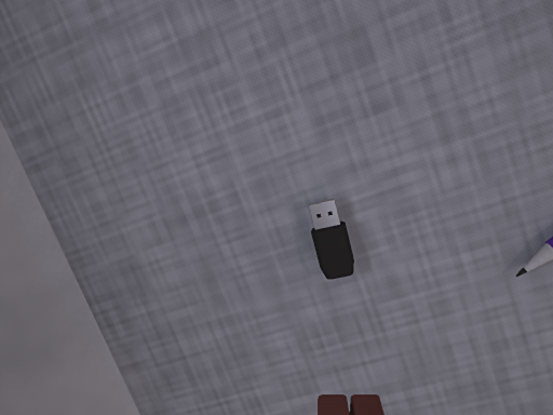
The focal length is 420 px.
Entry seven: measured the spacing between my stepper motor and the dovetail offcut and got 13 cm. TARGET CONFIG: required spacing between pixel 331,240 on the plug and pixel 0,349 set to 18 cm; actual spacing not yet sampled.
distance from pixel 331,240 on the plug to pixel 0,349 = 21 cm
